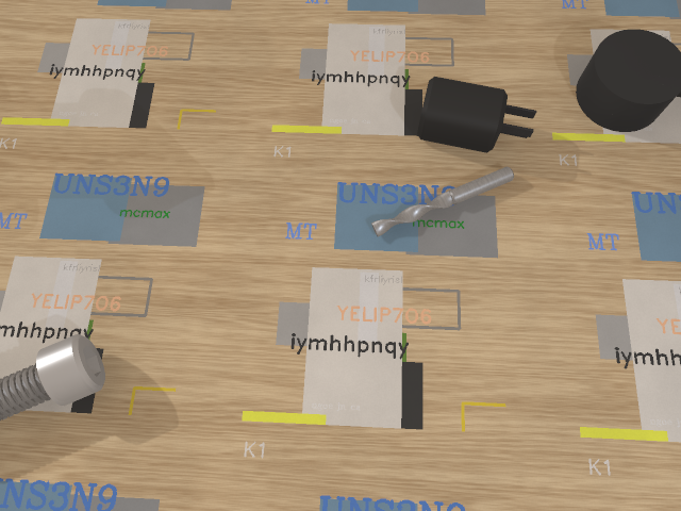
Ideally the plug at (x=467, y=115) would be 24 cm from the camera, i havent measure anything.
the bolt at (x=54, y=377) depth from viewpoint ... 26.6 cm
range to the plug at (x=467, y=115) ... 30.9 cm
